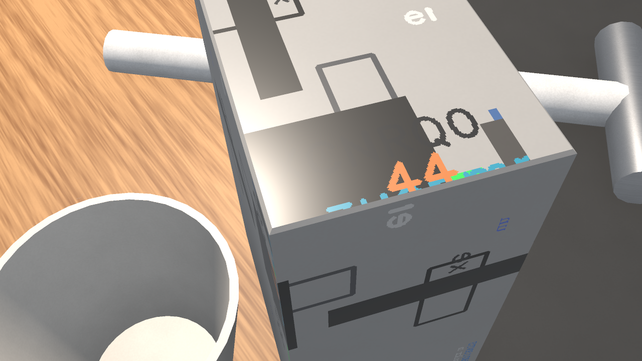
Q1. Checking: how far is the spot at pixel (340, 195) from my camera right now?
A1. About 4.5 inches

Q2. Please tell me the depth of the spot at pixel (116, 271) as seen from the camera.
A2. About 9.8 inches

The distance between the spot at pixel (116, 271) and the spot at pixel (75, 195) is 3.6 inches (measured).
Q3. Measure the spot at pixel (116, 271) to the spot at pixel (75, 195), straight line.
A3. 3.6 inches

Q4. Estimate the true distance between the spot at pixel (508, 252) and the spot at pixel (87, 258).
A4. About 6.5 inches

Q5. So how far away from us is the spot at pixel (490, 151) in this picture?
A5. About 4.8 inches

